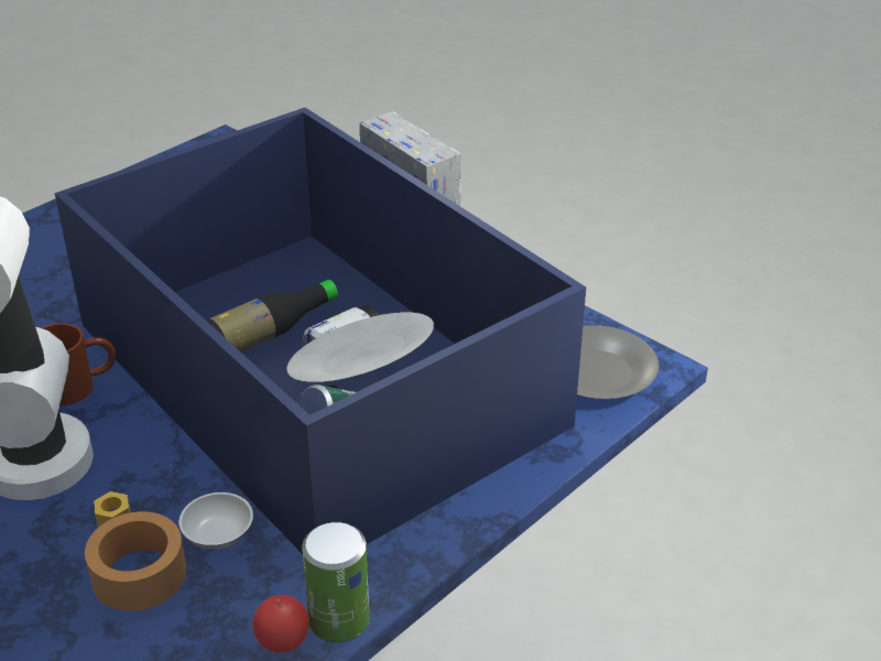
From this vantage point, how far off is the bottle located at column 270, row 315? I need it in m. 1.73 metres
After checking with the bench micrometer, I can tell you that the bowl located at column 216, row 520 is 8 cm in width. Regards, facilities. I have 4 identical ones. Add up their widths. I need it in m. 0.32 metres
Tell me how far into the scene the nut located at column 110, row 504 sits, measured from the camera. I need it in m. 1.45 metres
